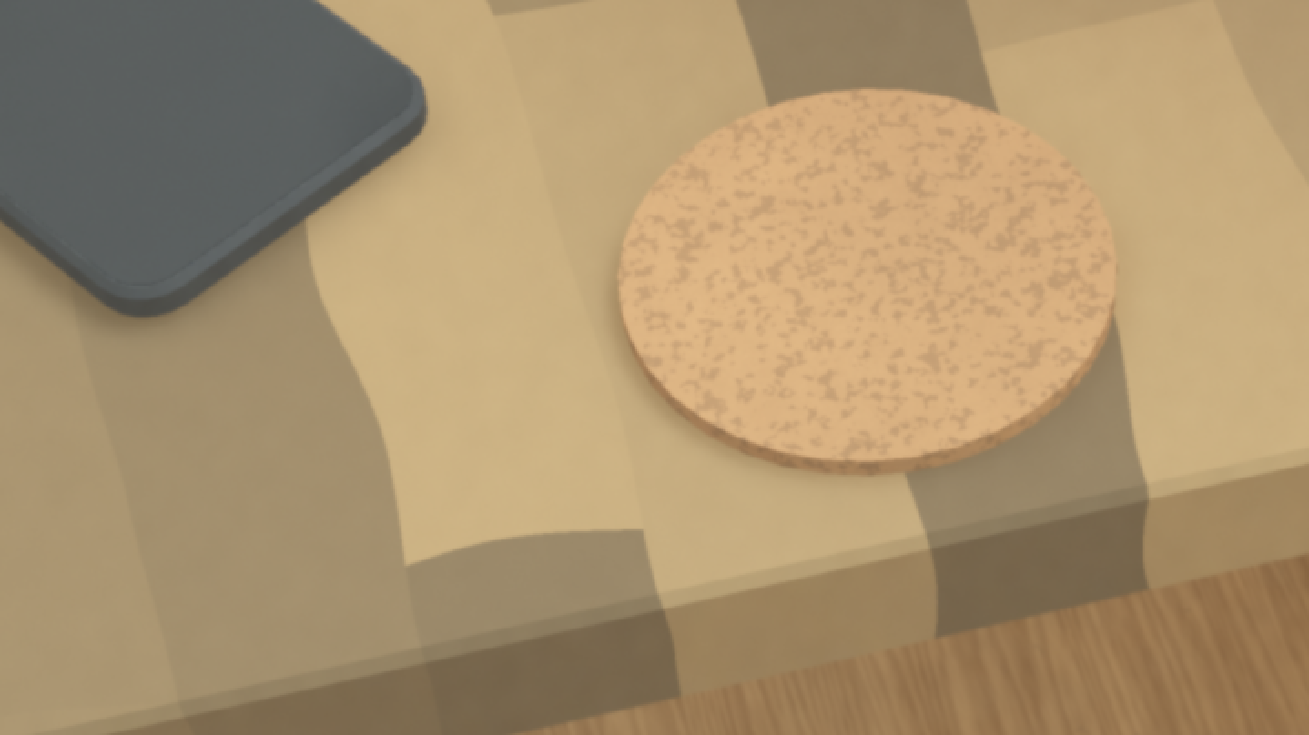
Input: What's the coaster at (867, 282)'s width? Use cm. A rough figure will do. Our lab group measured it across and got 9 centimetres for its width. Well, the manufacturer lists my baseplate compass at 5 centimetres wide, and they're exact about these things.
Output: 9 centimetres
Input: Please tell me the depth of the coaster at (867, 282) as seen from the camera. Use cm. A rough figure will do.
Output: Around 83 centimetres
